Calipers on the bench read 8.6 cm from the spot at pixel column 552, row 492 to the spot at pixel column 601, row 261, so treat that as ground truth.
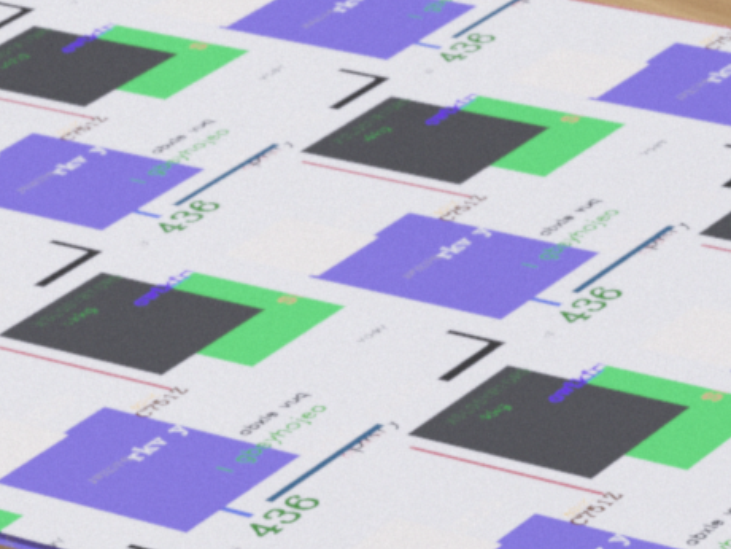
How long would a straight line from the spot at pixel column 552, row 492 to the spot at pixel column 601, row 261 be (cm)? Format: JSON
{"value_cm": 8.6}
